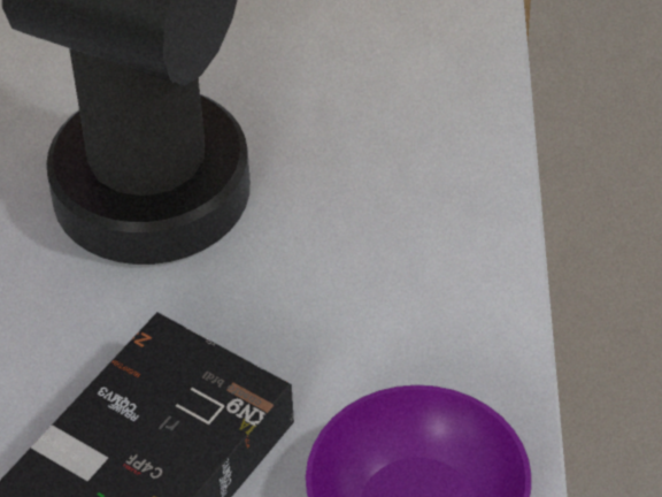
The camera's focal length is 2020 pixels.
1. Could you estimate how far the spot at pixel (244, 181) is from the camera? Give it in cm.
112.8 centimeters
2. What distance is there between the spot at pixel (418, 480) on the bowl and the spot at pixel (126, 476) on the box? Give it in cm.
14.7 centimeters
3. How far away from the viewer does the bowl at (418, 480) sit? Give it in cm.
102.2 centimeters
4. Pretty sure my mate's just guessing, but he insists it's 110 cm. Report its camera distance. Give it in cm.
102.2 centimeters
